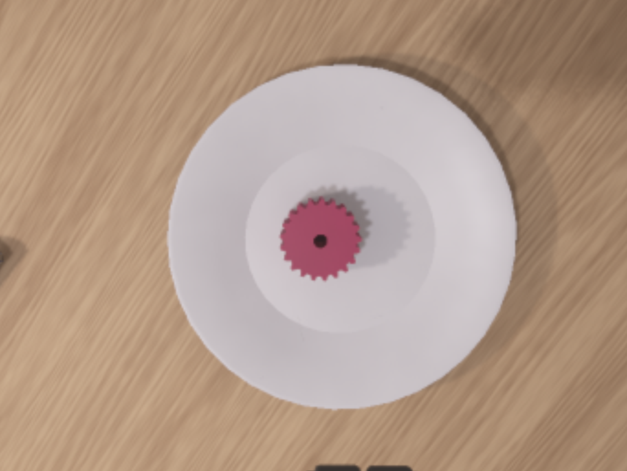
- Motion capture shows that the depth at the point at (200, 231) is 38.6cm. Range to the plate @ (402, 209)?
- The camera is 39.5cm from the plate @ (402, 209).
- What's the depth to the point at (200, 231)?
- That's 38.6cm.
